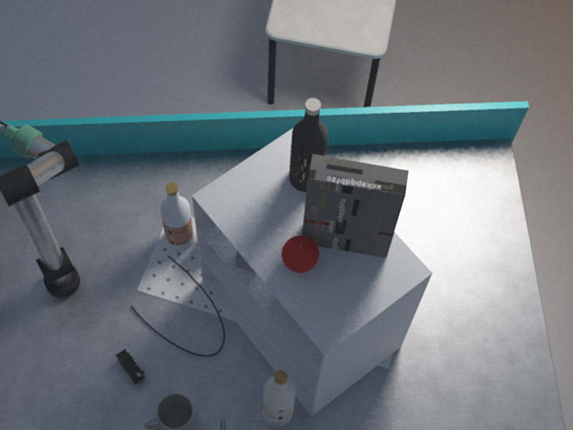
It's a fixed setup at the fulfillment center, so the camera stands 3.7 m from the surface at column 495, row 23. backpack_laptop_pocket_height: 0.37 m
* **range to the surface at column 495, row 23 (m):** 3.7
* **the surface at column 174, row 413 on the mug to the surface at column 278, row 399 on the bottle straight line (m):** 0.3
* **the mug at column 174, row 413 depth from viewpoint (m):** 2.21
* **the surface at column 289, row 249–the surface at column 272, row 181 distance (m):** 0.19
